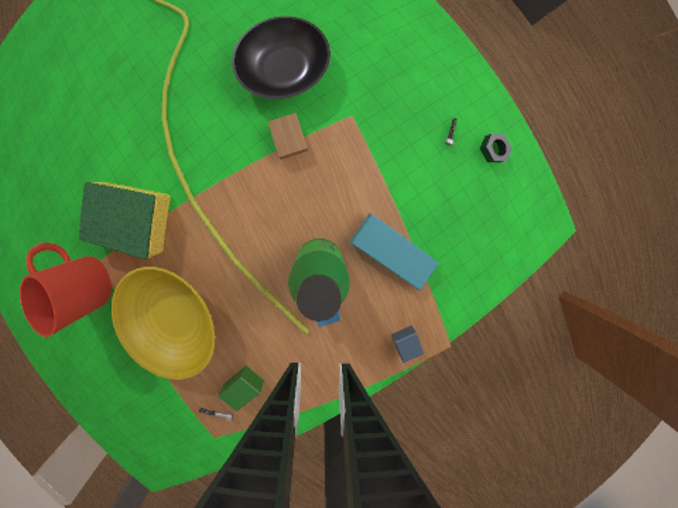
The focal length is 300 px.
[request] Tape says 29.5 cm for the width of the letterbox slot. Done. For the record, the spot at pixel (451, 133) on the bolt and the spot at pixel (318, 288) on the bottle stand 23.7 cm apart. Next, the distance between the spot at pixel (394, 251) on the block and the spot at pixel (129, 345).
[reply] 33.8 cm
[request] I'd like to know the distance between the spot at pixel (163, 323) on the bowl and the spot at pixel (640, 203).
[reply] 244.4 cm
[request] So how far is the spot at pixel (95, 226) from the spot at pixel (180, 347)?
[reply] 18.2 cm
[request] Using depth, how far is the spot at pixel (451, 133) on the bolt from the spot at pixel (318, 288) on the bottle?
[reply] 23.7 cm
